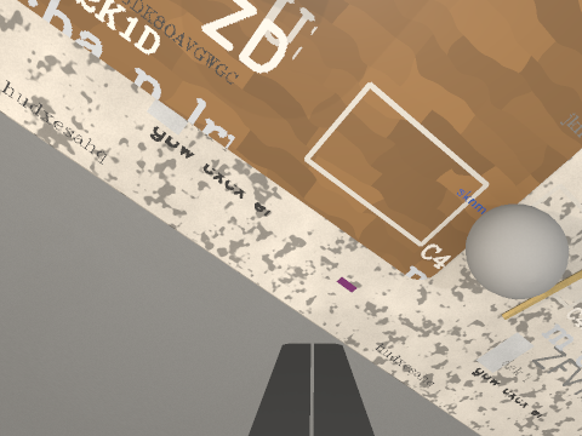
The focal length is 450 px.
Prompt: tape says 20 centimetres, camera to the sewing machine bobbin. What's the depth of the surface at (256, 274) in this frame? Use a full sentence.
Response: The distance from the camera to the surface at (256, 274) is 24 centimetres.

